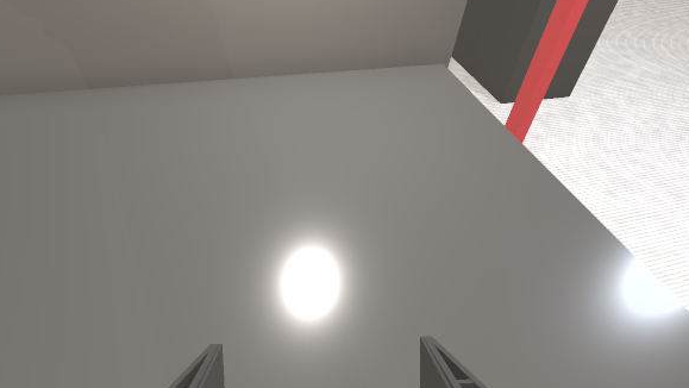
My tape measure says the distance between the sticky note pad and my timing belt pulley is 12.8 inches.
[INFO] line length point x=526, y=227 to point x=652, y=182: 62.7 inches
